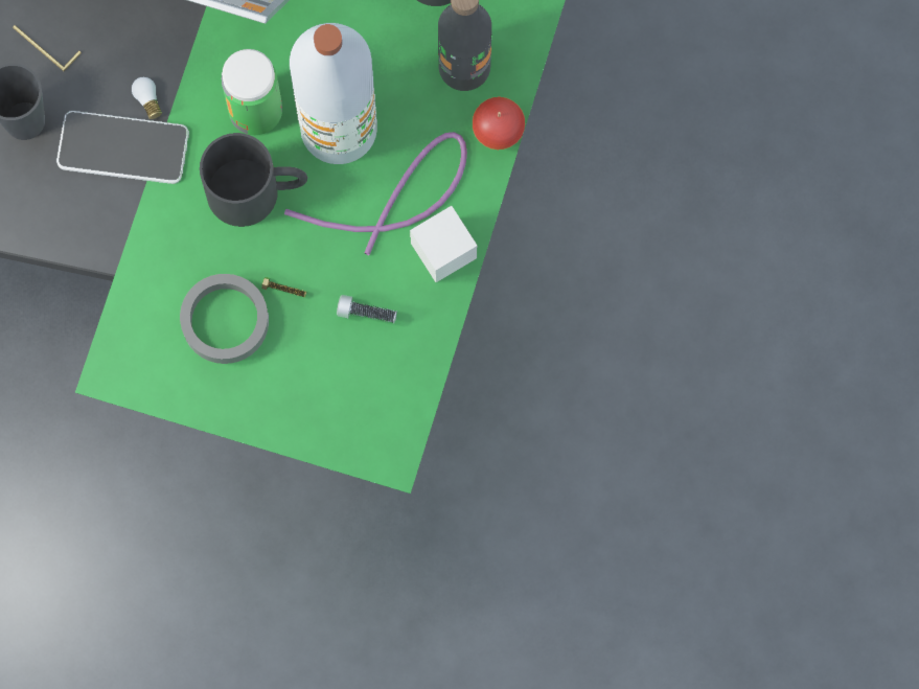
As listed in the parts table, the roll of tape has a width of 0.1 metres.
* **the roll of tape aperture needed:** 0.1 metres
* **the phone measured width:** 0.07 metres
